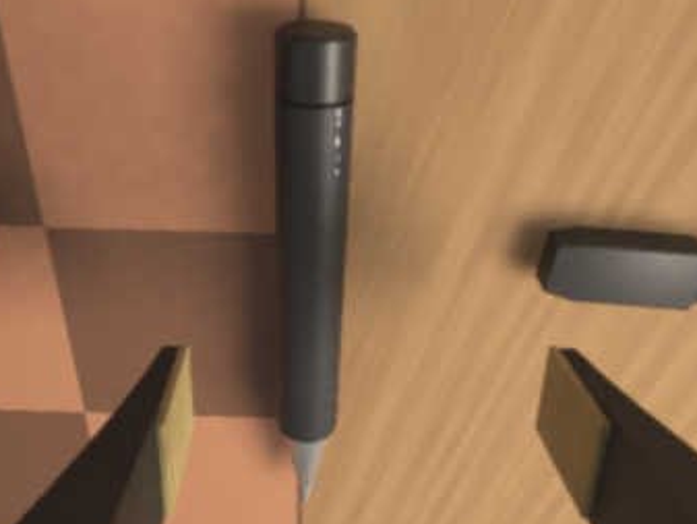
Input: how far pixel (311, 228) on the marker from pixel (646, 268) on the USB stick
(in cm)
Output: Roughly 6.8 centimetres
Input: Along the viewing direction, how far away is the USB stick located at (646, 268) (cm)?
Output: Roughly 13 centimetres
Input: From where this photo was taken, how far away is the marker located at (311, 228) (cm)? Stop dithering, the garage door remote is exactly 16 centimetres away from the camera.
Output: Roughly 11.5 centimetres
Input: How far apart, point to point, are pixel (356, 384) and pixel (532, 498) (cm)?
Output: Roughly 6.3 centimetres
